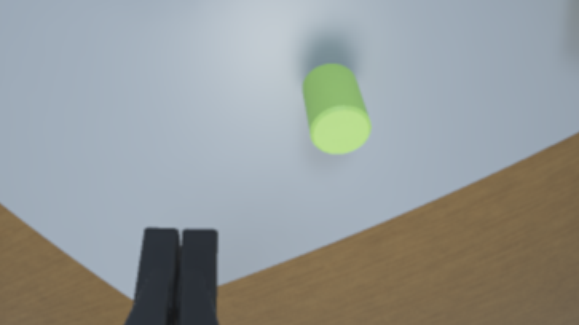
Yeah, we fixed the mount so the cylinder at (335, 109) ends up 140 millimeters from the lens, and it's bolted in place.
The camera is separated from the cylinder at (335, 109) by 140 millimeters.
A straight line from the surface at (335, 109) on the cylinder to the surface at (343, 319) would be 1662 millimeters long.
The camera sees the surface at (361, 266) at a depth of 1478 millimeters.
